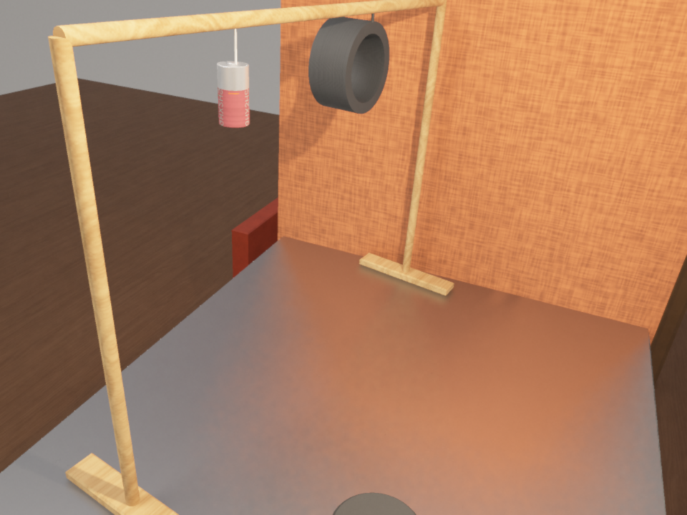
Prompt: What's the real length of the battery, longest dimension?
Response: 0.052m

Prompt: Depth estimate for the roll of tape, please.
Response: 0.622m

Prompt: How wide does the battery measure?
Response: 0.025m

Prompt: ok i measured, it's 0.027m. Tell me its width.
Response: 0.027m

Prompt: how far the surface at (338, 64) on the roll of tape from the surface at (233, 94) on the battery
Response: 0.197m

